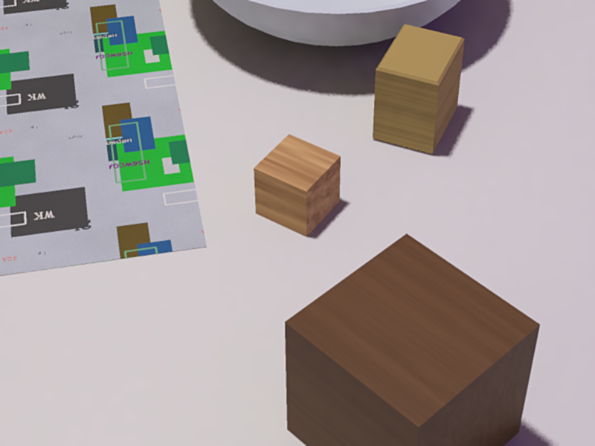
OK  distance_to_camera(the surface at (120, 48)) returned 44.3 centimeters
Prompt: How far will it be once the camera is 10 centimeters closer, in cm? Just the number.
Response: 34.3

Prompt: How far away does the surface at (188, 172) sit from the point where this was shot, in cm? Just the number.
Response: 39.5

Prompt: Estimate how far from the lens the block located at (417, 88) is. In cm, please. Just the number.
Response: 38.4

